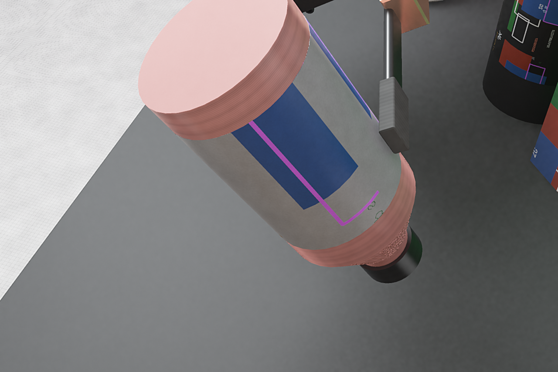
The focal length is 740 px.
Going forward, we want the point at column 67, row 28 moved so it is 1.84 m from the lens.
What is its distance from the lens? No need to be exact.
1.98 m
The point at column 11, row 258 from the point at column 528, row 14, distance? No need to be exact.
1.18 m
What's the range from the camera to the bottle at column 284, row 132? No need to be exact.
0.25 m
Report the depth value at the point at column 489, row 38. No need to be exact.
0.68 m
